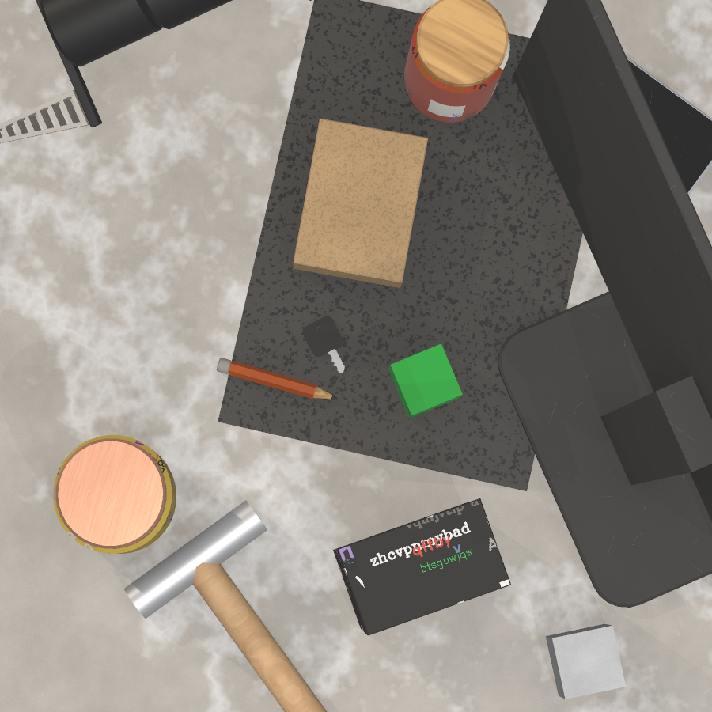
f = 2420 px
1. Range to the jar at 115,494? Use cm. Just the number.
169
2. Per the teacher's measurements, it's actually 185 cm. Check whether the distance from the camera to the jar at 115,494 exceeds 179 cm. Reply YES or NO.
YES
